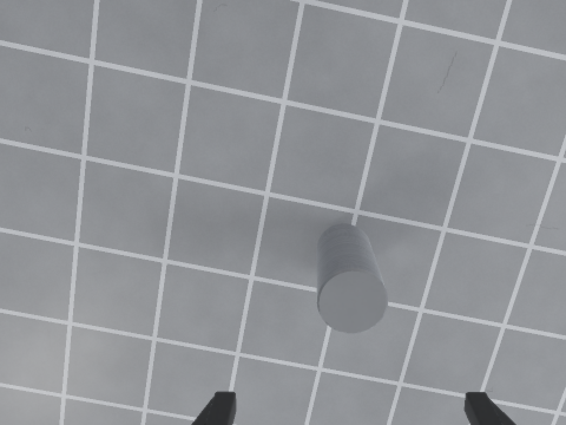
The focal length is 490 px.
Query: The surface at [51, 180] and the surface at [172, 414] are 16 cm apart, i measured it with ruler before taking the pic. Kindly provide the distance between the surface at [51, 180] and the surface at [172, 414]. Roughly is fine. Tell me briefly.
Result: I get 16 cm.
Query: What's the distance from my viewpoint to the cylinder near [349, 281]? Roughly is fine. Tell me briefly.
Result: That's 21 cm.
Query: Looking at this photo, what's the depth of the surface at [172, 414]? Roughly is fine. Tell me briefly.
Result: The camera is 31 cm from the surface at [172, 414].
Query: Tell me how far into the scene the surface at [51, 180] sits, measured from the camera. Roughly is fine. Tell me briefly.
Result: 28 cm.
